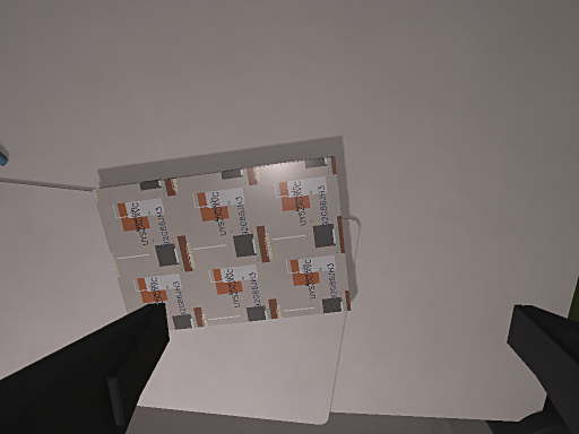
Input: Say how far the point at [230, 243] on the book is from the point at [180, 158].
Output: around 93 mm
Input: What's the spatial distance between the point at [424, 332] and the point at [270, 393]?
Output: around 181 mm
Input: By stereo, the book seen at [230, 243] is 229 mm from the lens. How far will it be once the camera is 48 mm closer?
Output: 181 mm
